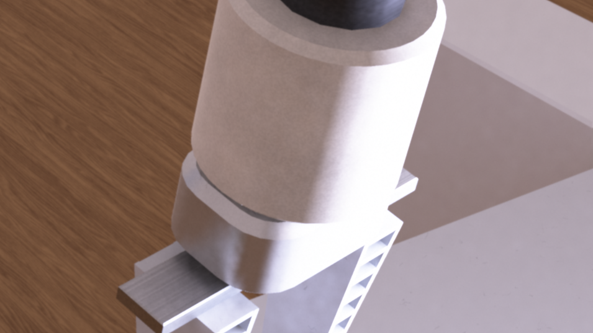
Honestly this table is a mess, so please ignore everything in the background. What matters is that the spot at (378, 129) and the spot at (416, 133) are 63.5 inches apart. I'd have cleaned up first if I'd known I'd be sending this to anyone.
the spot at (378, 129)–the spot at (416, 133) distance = 63.5 inches.
